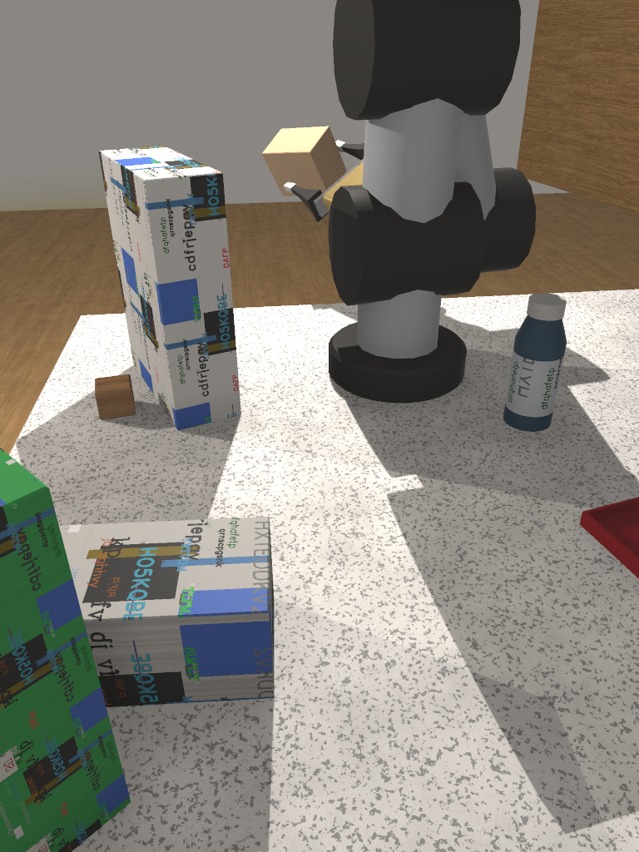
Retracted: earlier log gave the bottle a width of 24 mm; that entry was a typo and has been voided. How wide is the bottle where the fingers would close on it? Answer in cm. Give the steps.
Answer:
Distance from the camera ≈ 57.6 cm
Opposite edges: (511, 358), (562, 366)
Span in the image = √((562 - 511)² + (366 - 358)²) = 52 px
Focal length ≈ 670 px
Physical span = distance from the camera · span in the image / focal length = 57.6 · 52 / 670 = 4.5 cm
